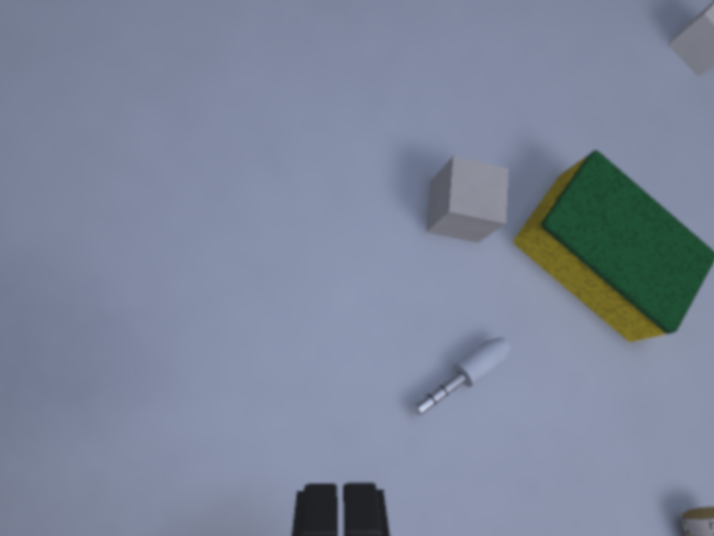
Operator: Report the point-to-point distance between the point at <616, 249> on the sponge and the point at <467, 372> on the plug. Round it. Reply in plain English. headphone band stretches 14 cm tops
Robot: The direct distance between the point at <616, 249> on the sponge and the point at <467, 372> on the plug works out to 10 cm.
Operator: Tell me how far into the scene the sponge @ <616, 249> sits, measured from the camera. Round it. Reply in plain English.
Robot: Seen from the camera, the sponge @ <616, 249> lies at a depth of 29 cm.
